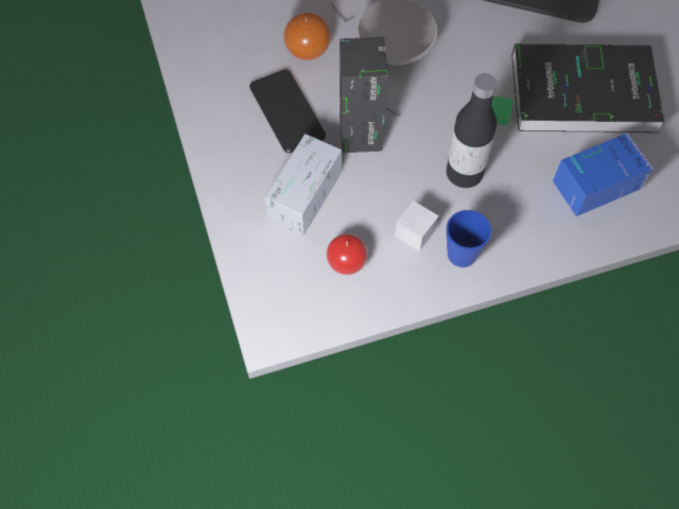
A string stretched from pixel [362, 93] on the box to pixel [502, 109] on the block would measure 0.27 m.
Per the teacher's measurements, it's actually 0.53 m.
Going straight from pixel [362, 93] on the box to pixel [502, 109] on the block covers 0.53 m.
